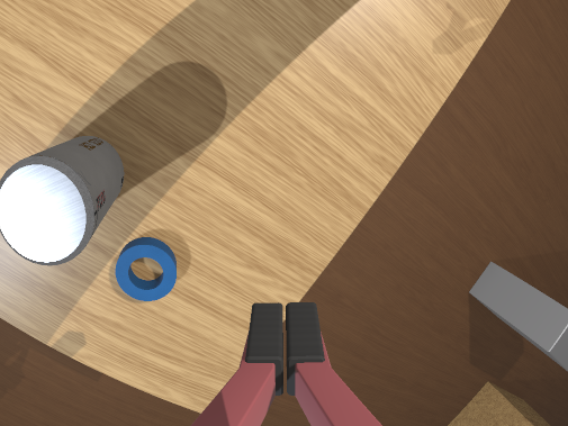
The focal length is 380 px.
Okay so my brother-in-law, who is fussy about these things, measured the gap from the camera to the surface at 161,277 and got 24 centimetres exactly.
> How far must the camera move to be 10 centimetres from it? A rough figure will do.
14 centimetres.
